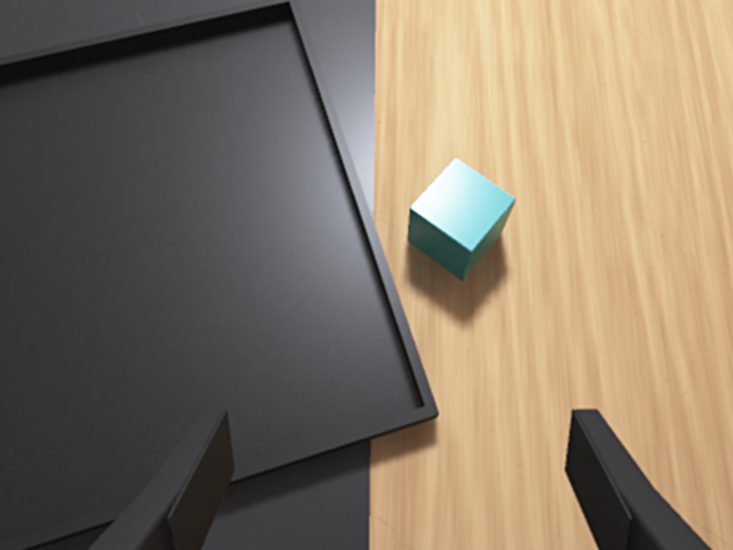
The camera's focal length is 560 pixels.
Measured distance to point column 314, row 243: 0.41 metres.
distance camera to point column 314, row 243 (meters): 0.41
